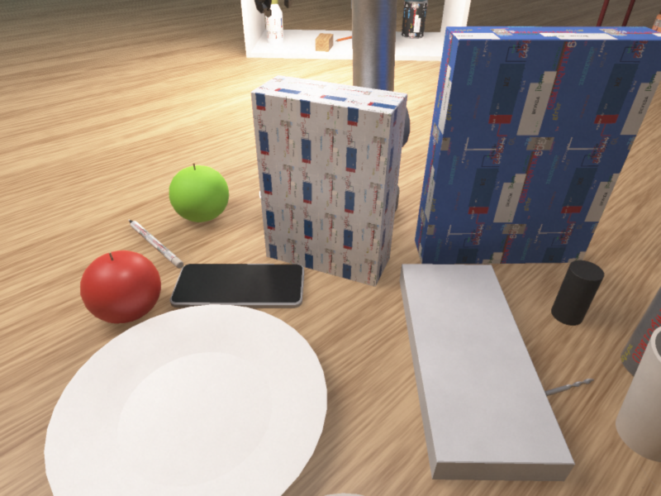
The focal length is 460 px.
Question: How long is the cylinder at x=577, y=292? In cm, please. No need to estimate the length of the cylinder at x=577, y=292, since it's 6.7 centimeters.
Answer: 6.7

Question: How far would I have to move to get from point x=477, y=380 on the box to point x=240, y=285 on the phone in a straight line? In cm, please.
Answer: 26.2

